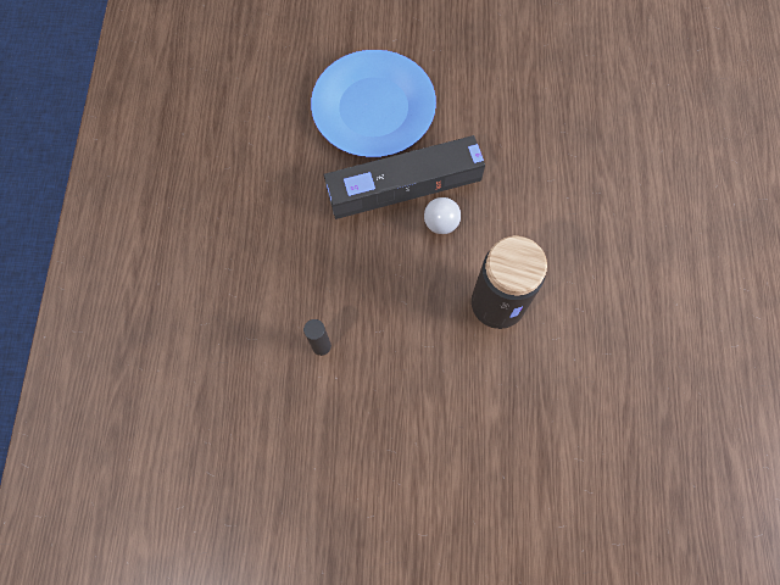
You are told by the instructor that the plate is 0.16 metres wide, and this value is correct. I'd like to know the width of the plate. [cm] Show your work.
Physical size = 16.0 cm, as given
No estimate is needed, so the answer is 16.0 cm.
